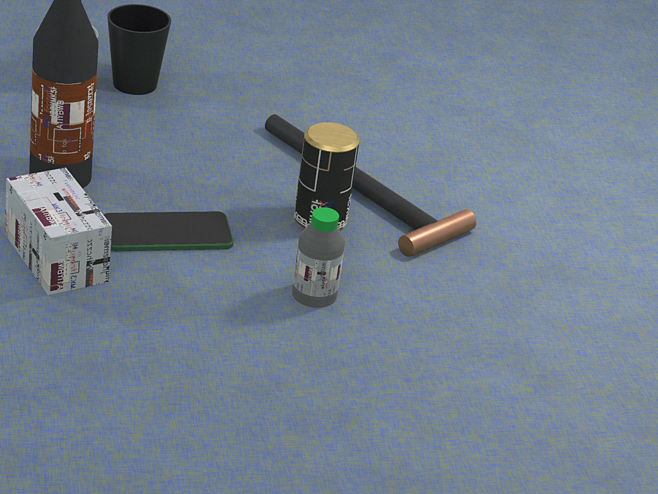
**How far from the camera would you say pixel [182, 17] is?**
The depth is 2.52 m.

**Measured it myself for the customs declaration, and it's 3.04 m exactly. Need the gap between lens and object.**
The depth is 3.04 m.

